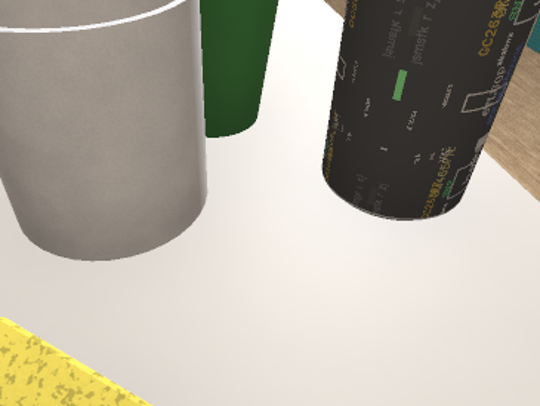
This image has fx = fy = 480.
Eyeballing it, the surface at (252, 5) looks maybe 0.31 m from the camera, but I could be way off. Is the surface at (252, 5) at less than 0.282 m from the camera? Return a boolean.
true
